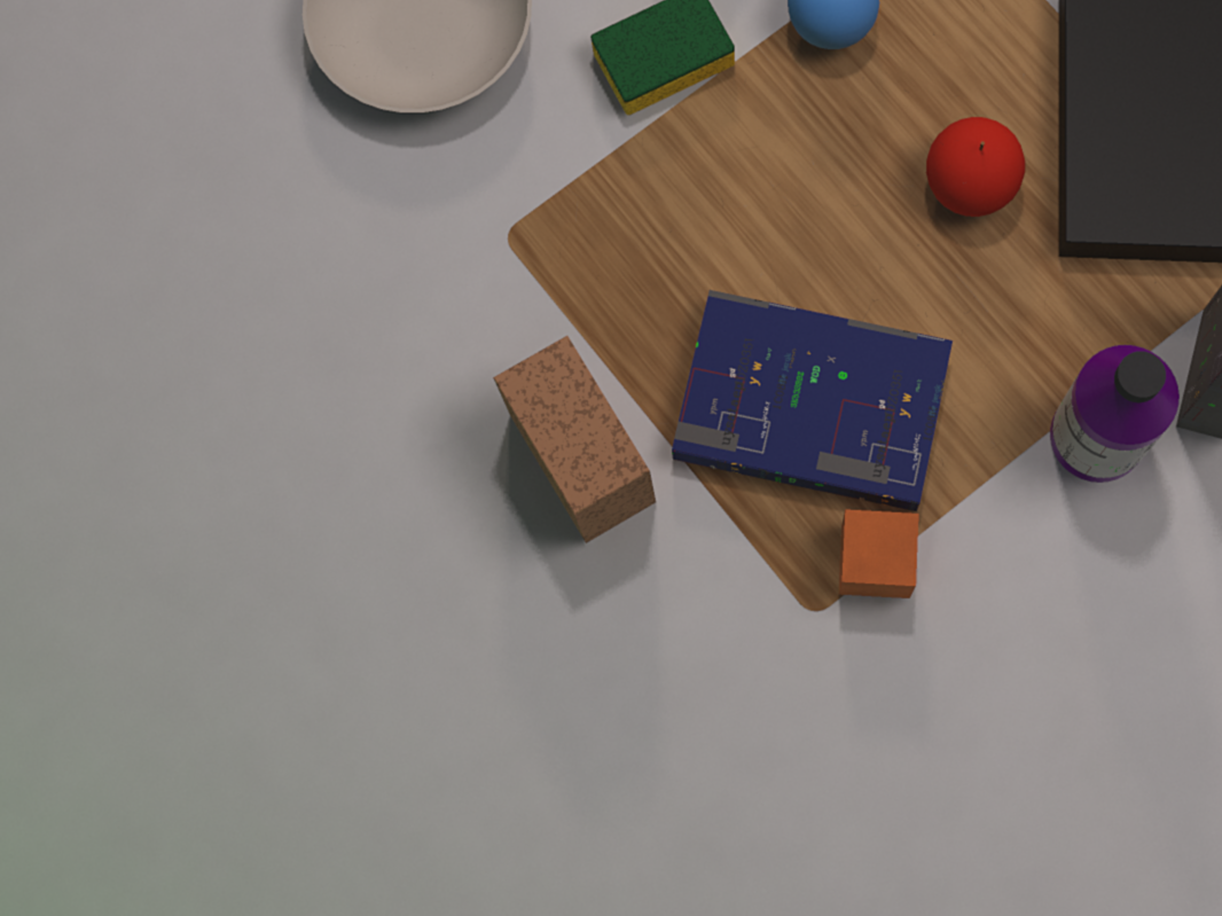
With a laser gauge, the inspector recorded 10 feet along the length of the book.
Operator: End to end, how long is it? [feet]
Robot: About 0.6 feet, going by the photo. Is 10 feet a typo?
